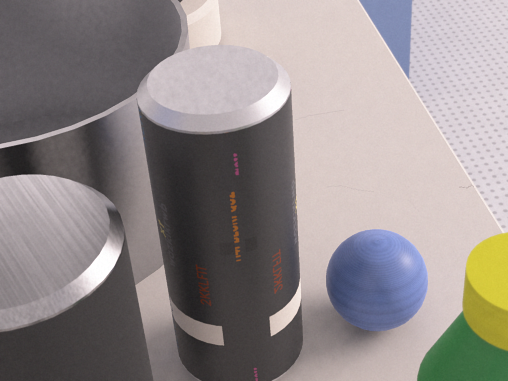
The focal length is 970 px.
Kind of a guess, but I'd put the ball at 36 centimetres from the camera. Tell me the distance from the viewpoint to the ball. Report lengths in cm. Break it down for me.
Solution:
Real span ~ 4.2 cm
Endpoints: (326, 280), (427, 280)
Apparent span = 427 - 326 = 101 px
Depth = focal length * real span / apparent span = 970 * 4.2 / 101 = 40.3 cm
